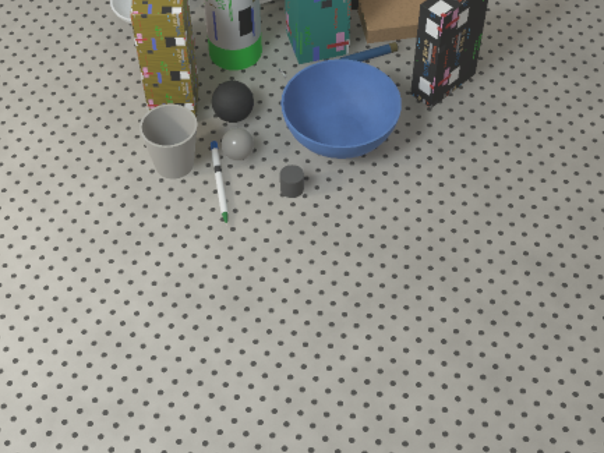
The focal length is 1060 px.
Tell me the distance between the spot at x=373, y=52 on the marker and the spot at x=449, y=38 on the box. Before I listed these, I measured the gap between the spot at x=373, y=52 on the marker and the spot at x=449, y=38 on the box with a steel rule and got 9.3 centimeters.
I get 9.3 centimeters.
